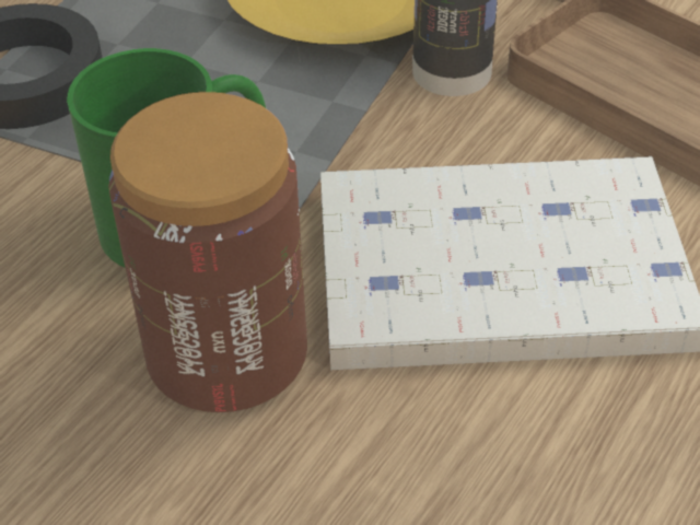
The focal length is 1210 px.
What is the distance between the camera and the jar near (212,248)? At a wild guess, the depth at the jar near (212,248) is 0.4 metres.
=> around 0.547 metres
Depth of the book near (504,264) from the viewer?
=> around 0.687 metres
